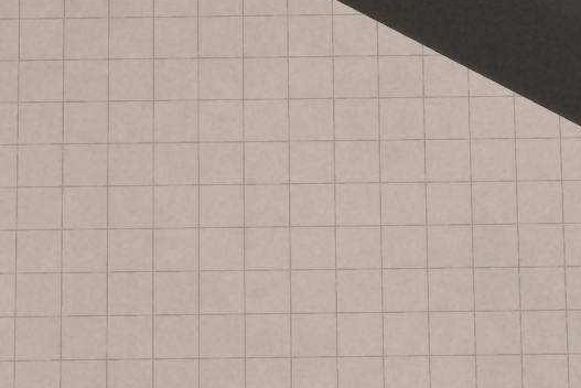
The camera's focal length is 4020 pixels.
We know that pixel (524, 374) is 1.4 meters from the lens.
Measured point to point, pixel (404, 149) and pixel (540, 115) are 0.05 meters apart.
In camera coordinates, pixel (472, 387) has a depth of 1.399 meters.
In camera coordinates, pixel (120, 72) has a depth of 1.439 meters.
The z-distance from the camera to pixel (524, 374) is 1.4 meters.
